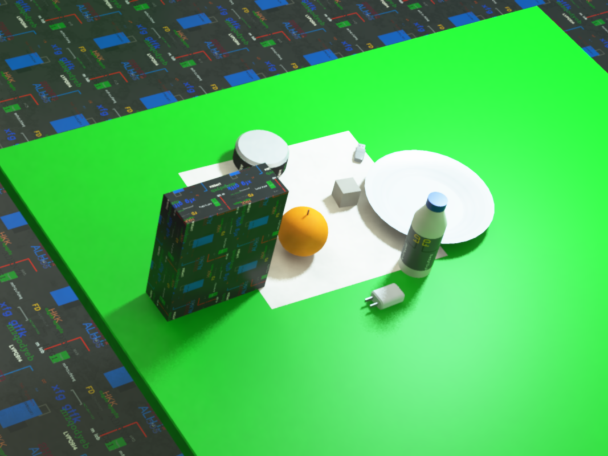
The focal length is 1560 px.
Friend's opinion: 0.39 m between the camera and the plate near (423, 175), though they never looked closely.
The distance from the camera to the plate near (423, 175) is 2.48 m.
